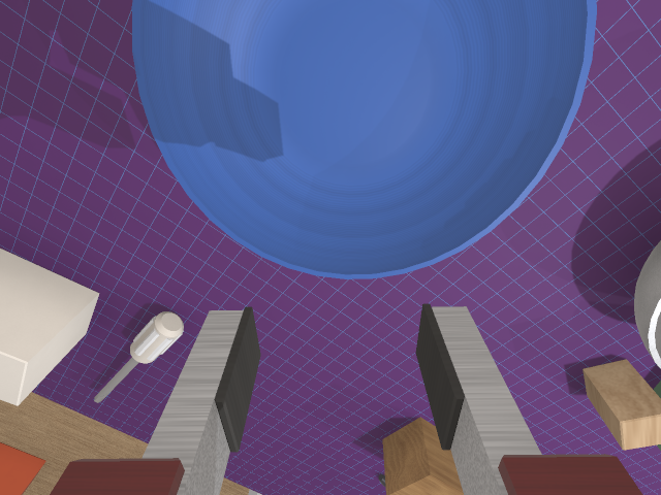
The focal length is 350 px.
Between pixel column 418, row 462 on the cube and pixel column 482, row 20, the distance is 29.6 centimetres.
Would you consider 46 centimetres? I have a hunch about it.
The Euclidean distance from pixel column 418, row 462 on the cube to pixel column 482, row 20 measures 29.6 centimetres.
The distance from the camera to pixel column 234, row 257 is 23 centimetres.
